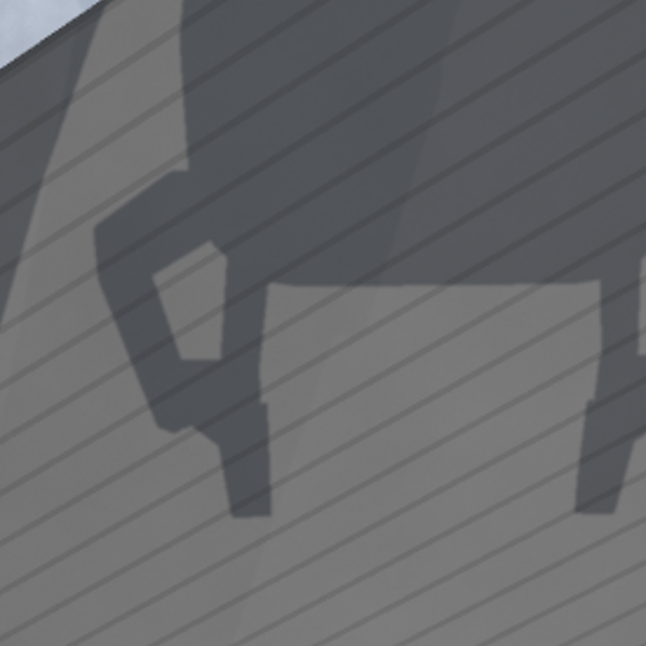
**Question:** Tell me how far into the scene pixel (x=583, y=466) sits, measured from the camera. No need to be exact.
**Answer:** 19 cm

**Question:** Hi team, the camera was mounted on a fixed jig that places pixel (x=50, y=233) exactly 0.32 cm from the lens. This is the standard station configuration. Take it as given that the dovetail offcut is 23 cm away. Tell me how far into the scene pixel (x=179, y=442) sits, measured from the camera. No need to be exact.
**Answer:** 19 cm

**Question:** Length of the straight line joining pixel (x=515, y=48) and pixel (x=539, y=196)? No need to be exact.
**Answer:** 3 cm

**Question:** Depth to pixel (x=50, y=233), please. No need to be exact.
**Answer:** It looks closer to 18 cm, so I'd double-check that 0.32 cm.

